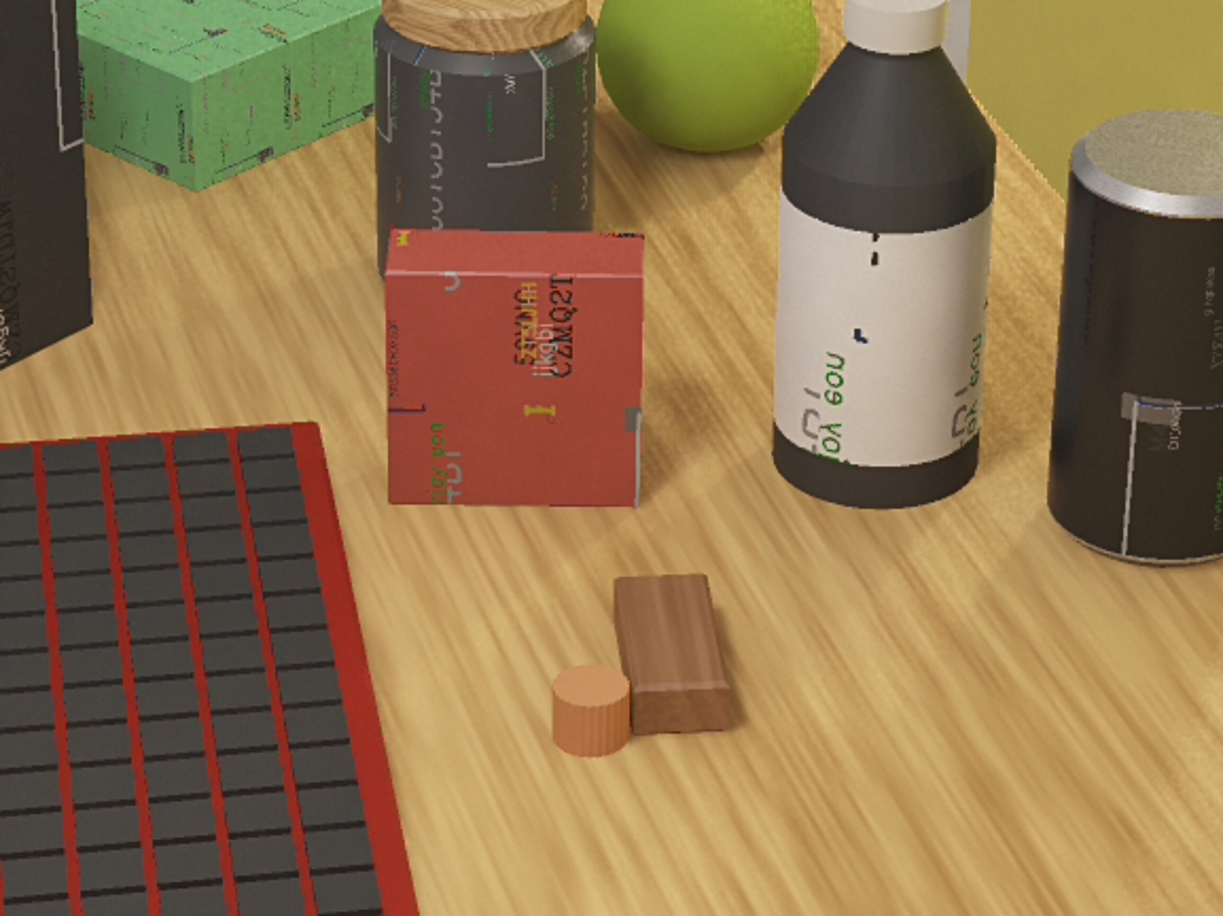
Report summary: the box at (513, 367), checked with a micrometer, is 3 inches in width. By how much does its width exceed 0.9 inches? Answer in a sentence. Going by the figure you gave, it's 2.1 inches.
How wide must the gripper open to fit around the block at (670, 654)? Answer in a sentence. The physical width of the block at (670, 654) comes out to 1.1 inches.
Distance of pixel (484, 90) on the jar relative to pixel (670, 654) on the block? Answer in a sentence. The vector from pixel (670, 654) on the block to pixel (484, 90) on the jar has a length of 9.5 inches.
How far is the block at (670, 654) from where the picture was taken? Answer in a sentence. The depth of the block at (670, 654) is 46 inches.
